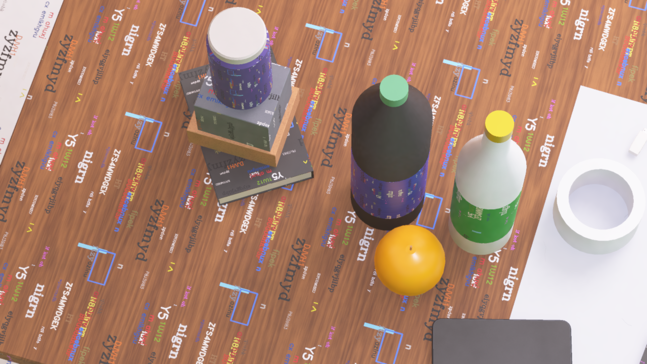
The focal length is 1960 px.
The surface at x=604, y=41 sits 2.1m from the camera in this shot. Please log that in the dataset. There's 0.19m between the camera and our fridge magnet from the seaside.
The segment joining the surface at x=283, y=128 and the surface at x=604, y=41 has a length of 0.4m.
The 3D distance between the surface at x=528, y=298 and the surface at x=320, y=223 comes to 0.2m.
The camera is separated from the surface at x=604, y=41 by 2.1m.
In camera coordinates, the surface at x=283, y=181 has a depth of 2m.
